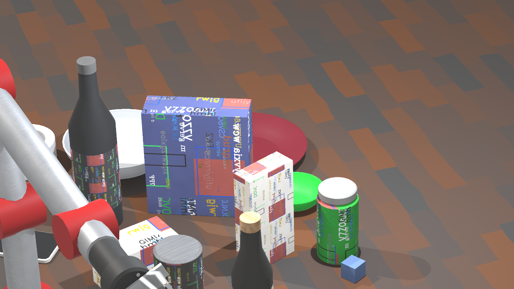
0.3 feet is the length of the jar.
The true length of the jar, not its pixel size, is 0.3 feet.
